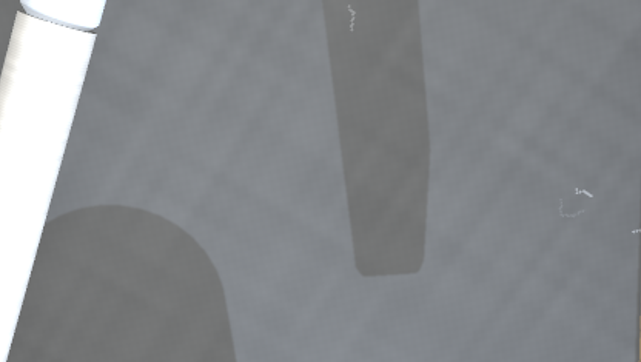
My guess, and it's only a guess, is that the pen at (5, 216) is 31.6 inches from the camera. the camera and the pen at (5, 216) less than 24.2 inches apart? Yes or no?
yes
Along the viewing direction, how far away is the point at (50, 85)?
about 3 inches
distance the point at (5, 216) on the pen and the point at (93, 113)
about 0.7 inches
